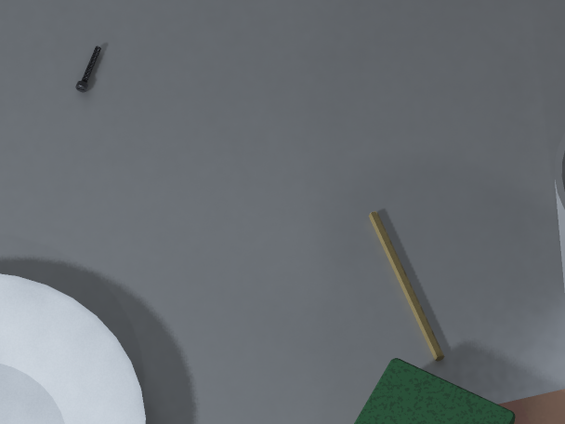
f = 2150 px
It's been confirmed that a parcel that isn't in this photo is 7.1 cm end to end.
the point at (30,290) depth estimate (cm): 95.7
